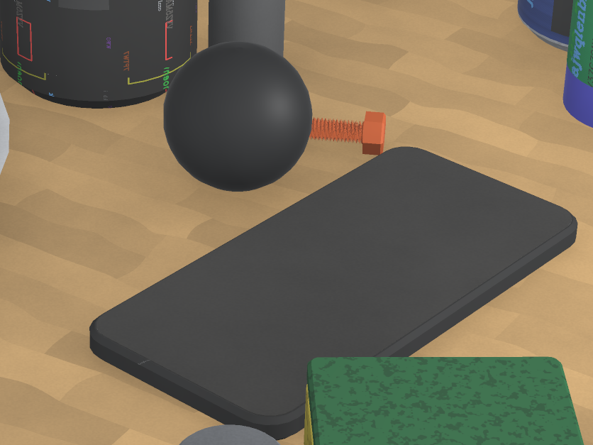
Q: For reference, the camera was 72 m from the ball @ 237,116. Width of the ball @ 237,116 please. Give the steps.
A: 72 m can't be right, so I'll go by the picture.
Depth: about 71.5 cm
Edges: (163, 116), (311, 116)
Apparent span = 311 - 163 = 148 px
Focal length: about 2250 px
True span = depth * apparent span / focal length = 71.5 * 148 / 2250 = 4.7 cm
